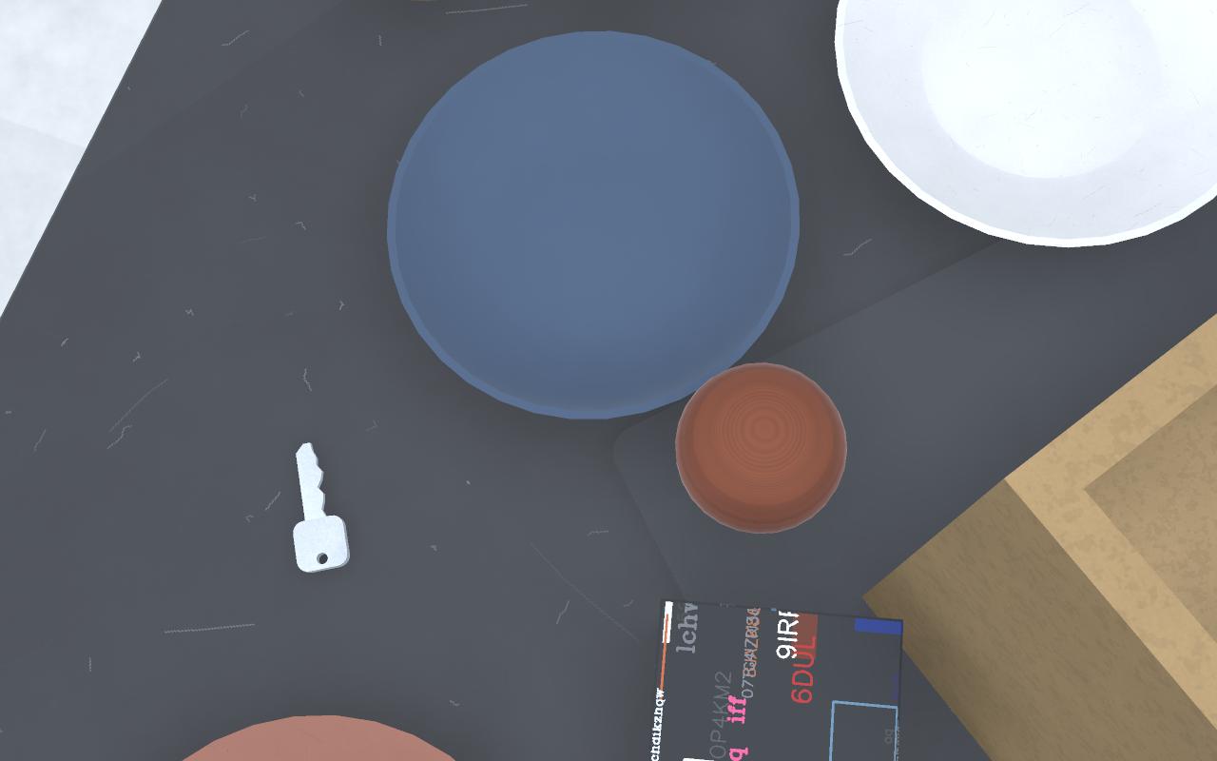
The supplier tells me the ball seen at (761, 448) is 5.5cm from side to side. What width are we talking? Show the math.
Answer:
Physical size: about 5.5 cm (from the question)
Answer: 5.5 cm
